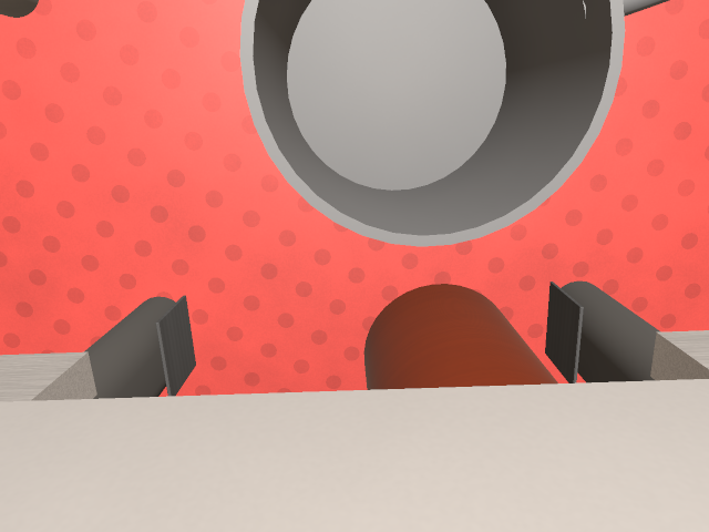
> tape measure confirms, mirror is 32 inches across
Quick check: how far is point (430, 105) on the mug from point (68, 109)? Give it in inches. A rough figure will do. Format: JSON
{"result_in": 6}
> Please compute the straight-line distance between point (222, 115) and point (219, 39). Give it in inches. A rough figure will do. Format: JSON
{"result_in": 1}
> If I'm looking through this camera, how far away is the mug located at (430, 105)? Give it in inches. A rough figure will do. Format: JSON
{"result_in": 8}
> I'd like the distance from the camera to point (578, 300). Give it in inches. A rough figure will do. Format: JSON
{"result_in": 5}
